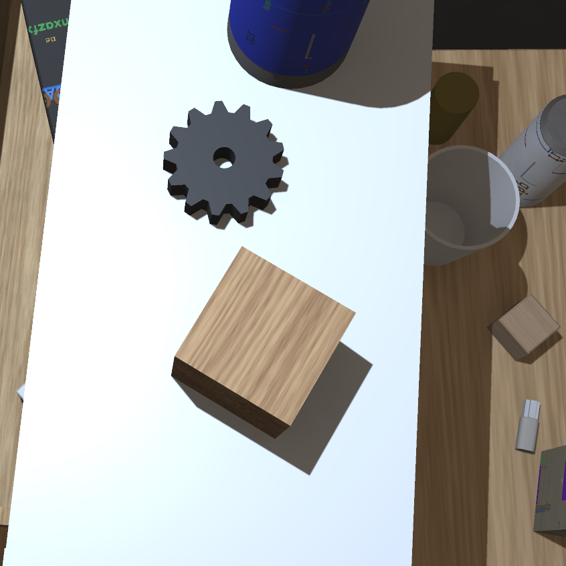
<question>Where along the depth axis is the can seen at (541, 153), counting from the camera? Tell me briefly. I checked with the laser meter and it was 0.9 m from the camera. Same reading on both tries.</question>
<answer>That's 0.9 m.</answer>
